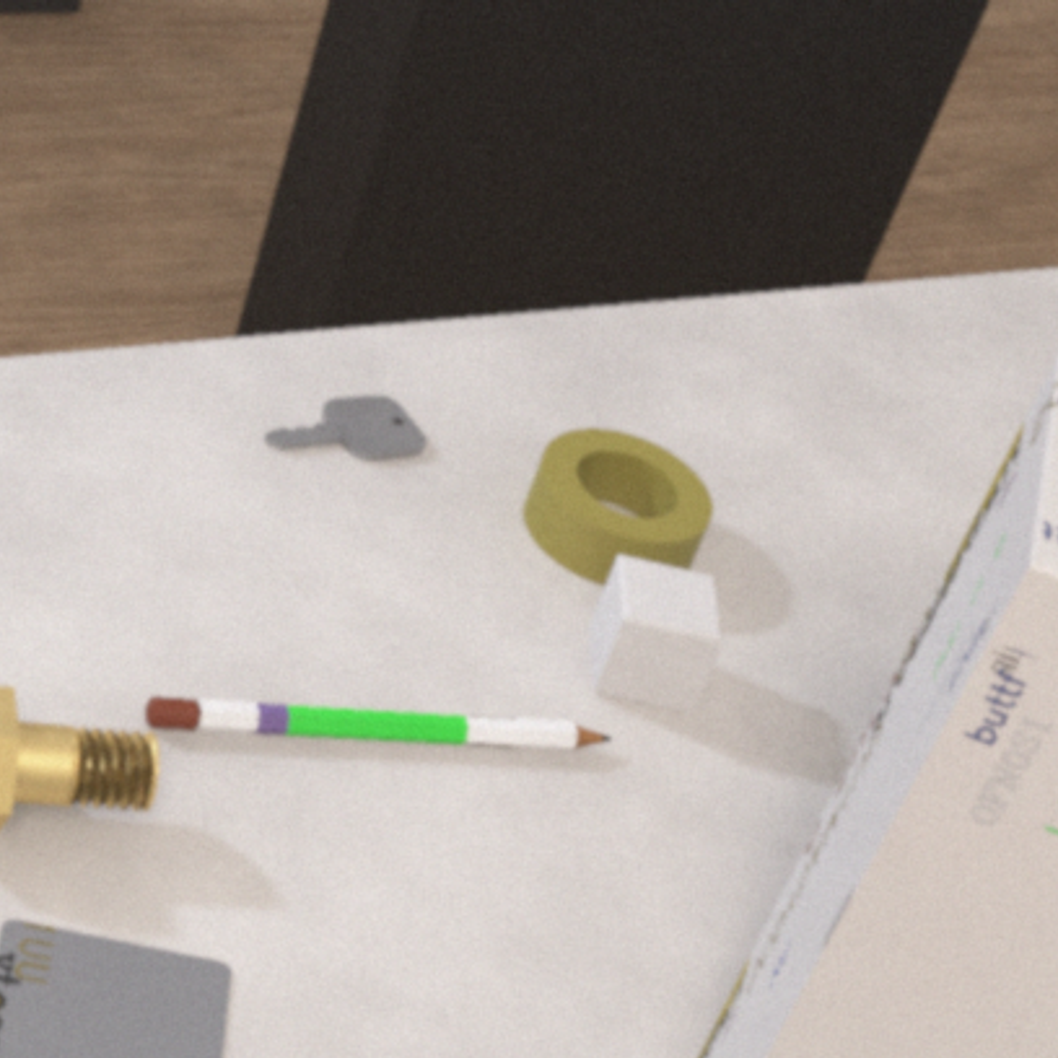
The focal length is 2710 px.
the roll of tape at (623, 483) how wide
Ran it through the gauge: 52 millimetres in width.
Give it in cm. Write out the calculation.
True size ≈ 5.2 cm (given)
There's nothing to calculate: the width is 5.2 cm.
